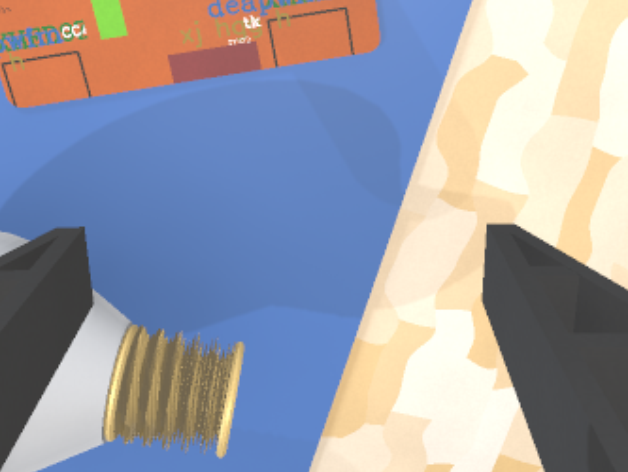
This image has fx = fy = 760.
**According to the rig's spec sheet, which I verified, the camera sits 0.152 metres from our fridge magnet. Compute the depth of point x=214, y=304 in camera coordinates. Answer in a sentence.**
Point x=214, y=304 is at a depth of 0.197 metres.

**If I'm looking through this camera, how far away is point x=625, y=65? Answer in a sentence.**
Along the camera's viewing axis, point x=625, y=65 is 0.172 metres out.

